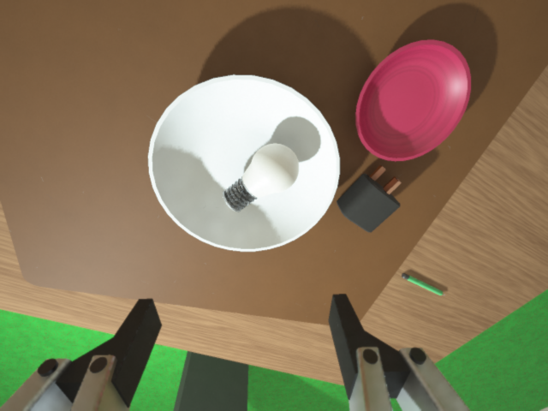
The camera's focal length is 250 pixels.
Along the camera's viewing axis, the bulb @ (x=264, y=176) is 8.3 in out.
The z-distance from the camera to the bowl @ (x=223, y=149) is 9.5 in.
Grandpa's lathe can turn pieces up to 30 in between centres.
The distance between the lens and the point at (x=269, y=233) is 10.8 in.
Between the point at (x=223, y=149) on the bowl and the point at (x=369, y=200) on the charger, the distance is 5.9 in.
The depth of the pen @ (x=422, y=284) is 14.1 in.
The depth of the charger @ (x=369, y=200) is 9.6 in.
